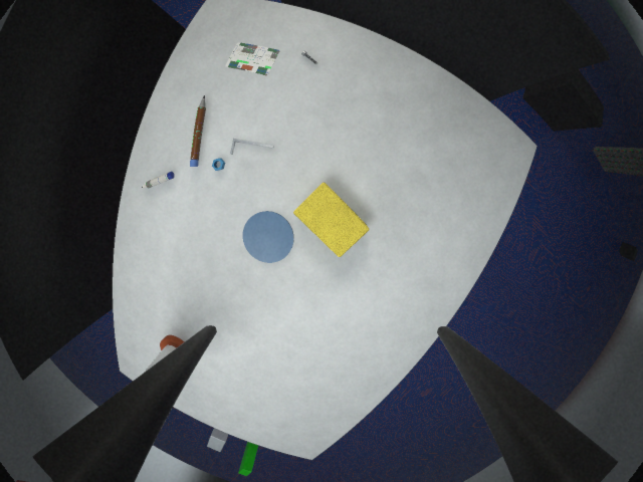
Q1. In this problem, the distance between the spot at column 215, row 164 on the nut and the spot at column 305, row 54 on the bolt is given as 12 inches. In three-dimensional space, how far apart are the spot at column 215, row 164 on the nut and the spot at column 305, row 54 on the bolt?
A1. 12 inches

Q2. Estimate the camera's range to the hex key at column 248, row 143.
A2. About 18 inches

